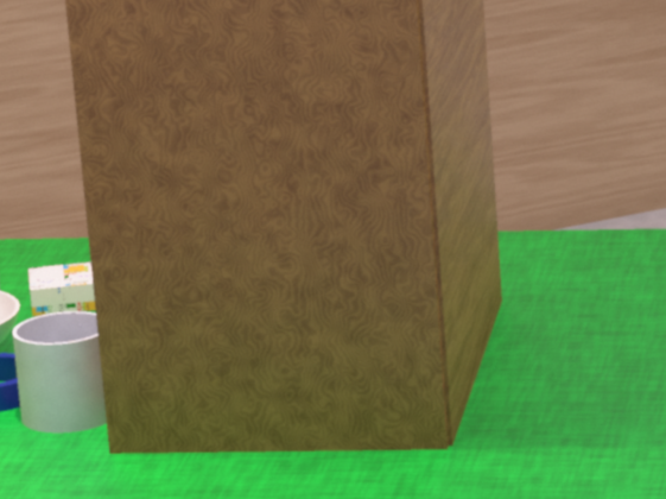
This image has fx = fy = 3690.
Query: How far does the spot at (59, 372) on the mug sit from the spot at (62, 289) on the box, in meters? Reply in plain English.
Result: I get 0.34 m.
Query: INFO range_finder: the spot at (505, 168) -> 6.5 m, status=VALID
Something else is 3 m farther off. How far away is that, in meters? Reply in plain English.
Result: That comes to 9.5 m.
